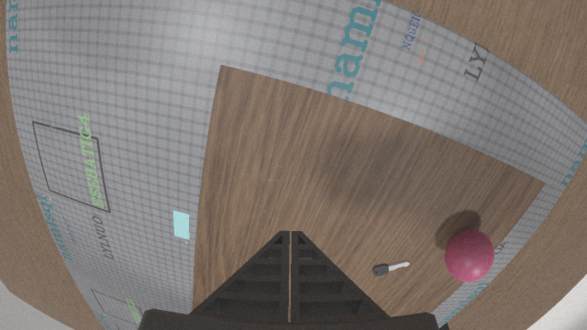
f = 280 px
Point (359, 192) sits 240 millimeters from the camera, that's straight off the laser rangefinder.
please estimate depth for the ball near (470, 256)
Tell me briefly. 226 millimeters.
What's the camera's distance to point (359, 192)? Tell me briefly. No need to estimate: it's 240 millimeters.
